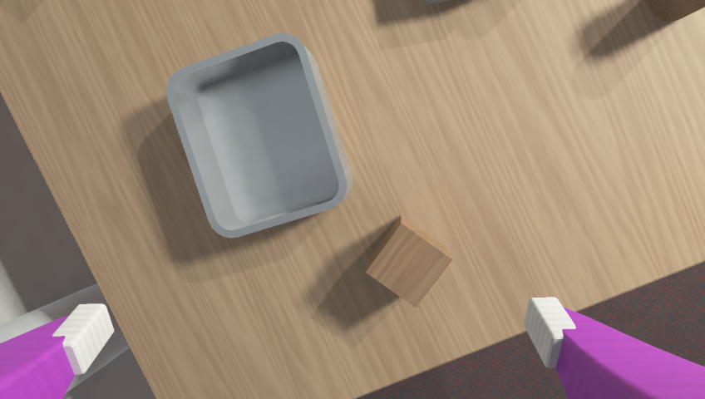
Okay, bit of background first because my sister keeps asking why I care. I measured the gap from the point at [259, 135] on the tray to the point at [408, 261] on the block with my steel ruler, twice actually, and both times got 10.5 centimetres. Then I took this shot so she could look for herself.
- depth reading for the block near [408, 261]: 20.5 centimetres
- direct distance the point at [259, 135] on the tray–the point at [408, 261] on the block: 10.5 centimetres
